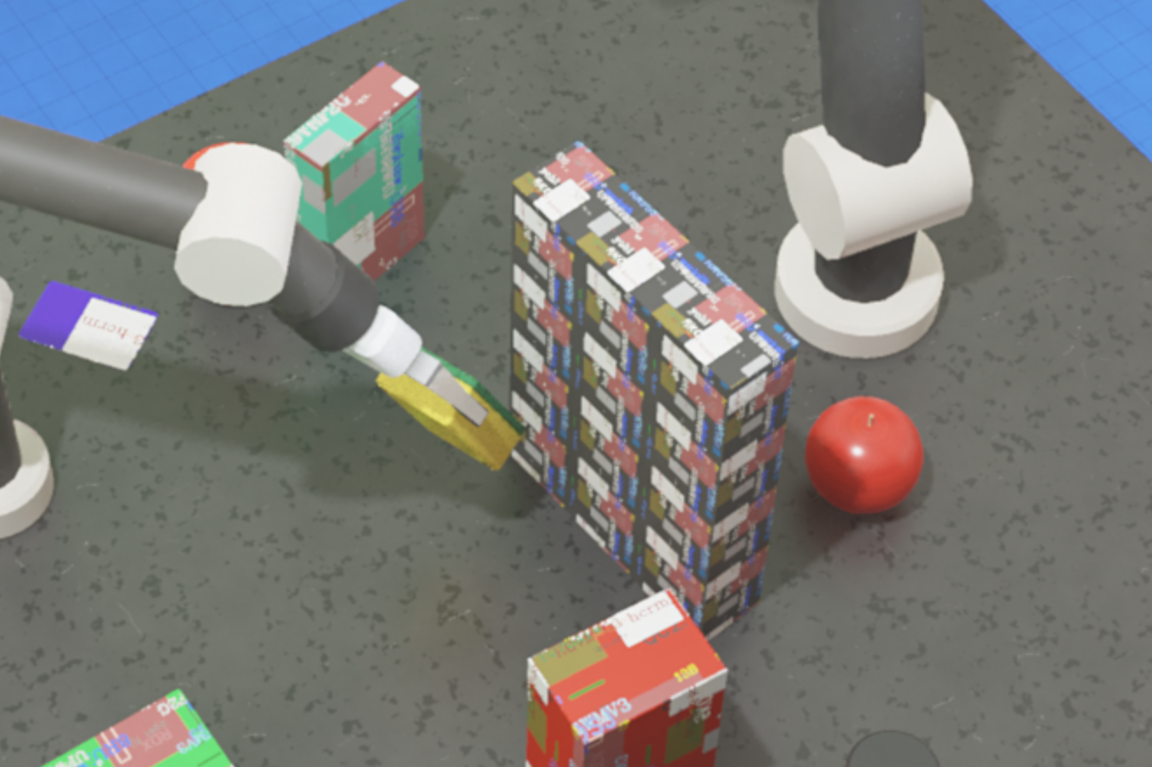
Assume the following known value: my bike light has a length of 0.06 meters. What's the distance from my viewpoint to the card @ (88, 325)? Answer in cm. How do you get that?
Physical size ~ 8.2 cm
Endpoints: (36, 309), (141, 341)
Apparent size = sqrt((141 - 36)**2 + (341 - 309)**2) = 110 px
Focal length ~ 2730 px
Depth = focal length * physical size / apparent size = 2730 * 8.2 / 110 = 203.5 cm
